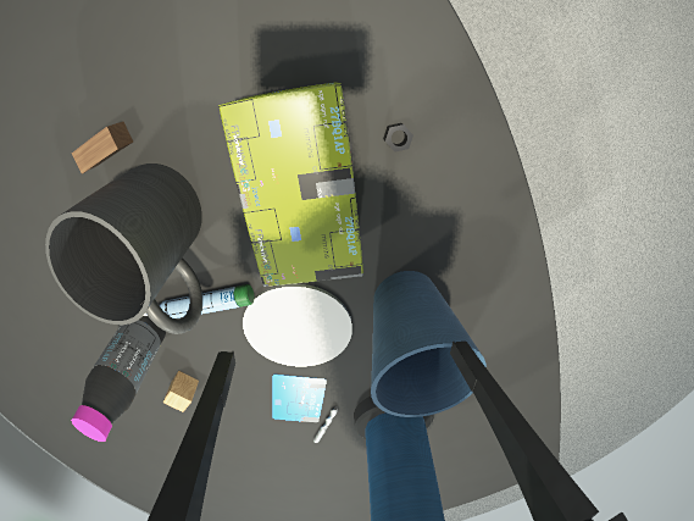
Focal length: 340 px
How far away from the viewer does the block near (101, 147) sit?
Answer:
Approximately 0.171 meters
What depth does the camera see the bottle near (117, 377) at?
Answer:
Approximately 0.204 meters
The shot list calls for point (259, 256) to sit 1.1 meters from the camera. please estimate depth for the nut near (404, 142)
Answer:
Approximately 0.203 meters
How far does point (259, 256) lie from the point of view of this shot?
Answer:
Approximately 0.189 meters
